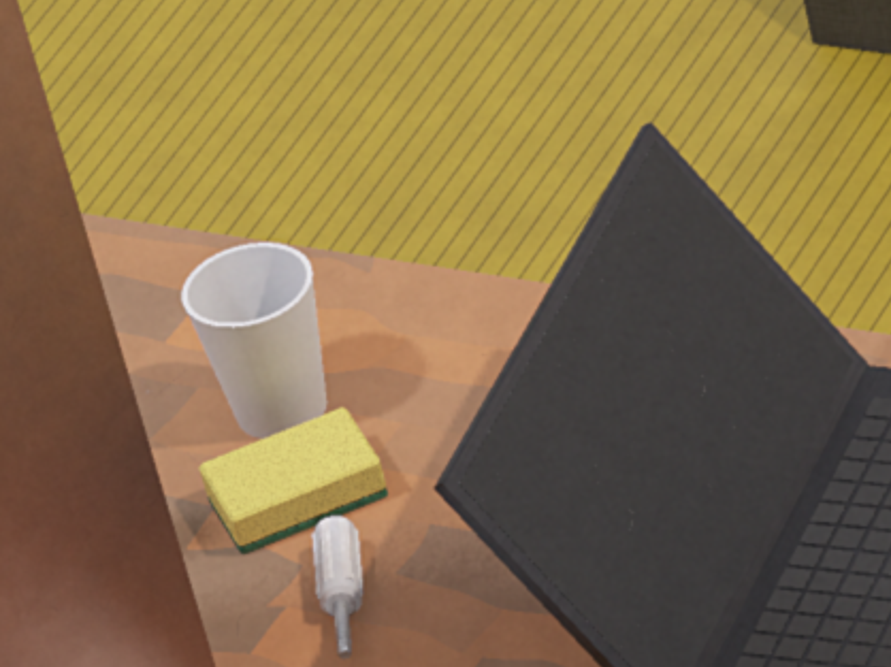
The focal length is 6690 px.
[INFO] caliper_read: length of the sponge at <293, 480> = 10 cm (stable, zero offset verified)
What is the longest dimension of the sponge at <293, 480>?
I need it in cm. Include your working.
True size ≈ 10.0 cm (given)
No estimate is needed, so the answer is 10.0 cm.
